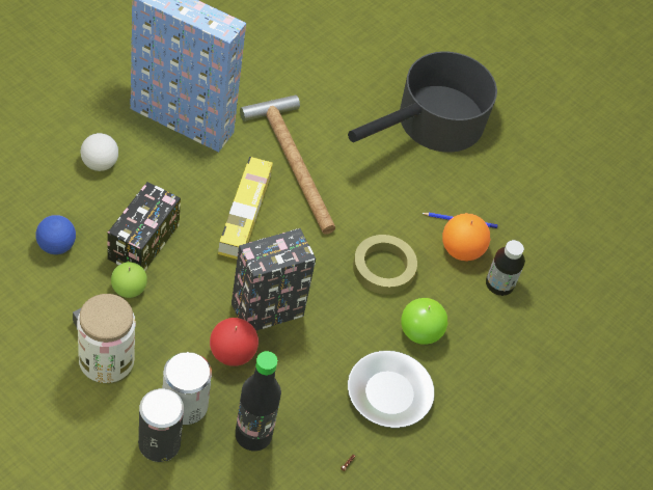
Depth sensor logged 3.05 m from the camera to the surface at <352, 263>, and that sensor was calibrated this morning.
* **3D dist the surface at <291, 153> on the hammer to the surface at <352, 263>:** 0.31 m
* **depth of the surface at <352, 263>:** 3.05 m
